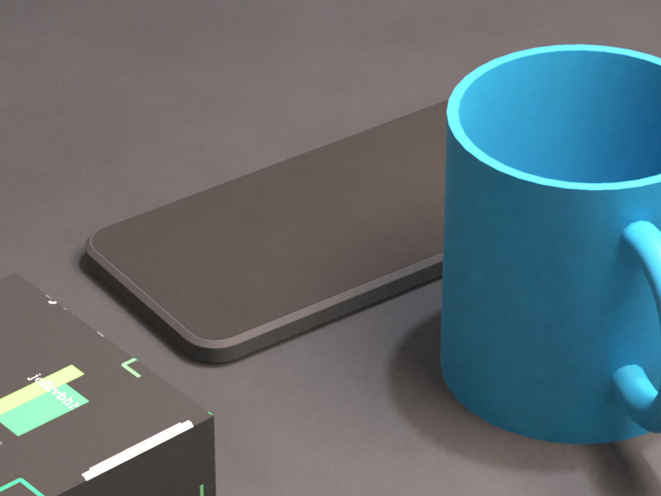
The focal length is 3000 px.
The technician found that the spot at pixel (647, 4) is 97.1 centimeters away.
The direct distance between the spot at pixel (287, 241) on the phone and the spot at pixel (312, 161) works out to 4.3 centimeters.
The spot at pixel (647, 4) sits 97.1 centimeters from the camera.
